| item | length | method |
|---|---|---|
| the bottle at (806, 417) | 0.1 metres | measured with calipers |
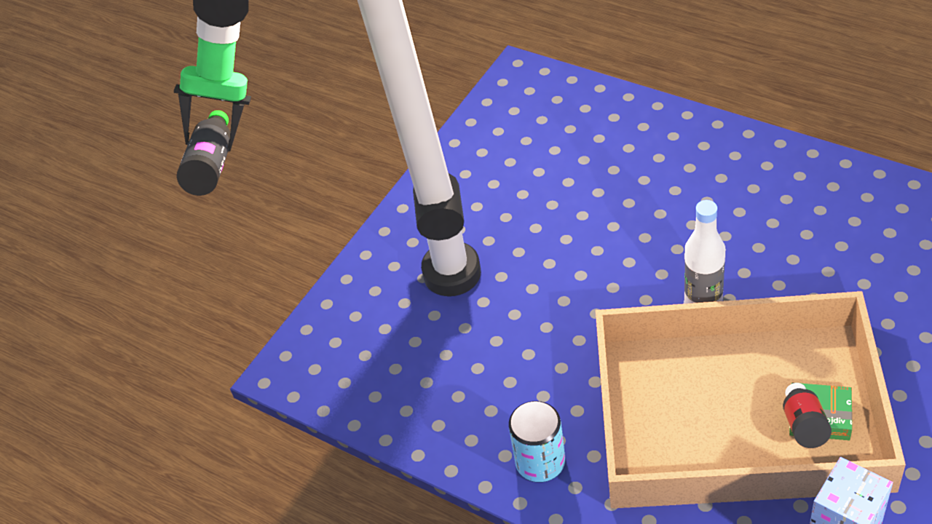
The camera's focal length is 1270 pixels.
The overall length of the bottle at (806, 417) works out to 0.1 metres.
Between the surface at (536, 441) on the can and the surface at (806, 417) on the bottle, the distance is 0.38 metres.
